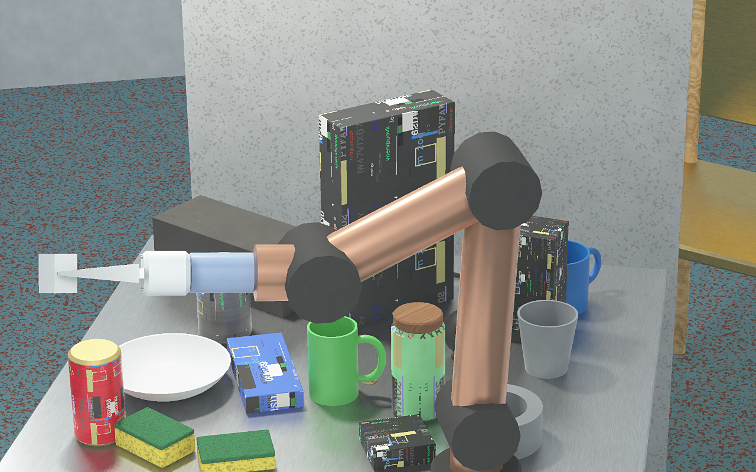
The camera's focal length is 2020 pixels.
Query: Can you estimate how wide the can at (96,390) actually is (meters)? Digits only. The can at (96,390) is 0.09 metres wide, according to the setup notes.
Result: 0.09
